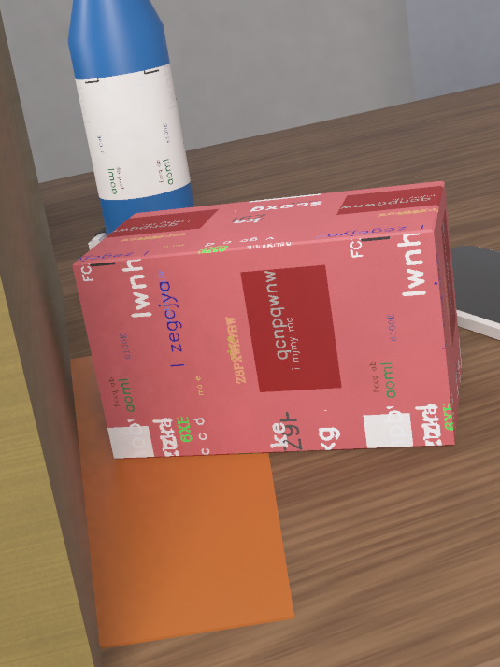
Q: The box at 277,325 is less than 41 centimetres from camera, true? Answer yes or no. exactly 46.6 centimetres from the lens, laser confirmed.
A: No.
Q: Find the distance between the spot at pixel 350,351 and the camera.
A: 46.3 centimetres.
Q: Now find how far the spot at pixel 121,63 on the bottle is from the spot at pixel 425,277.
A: 44.3 centimetres.
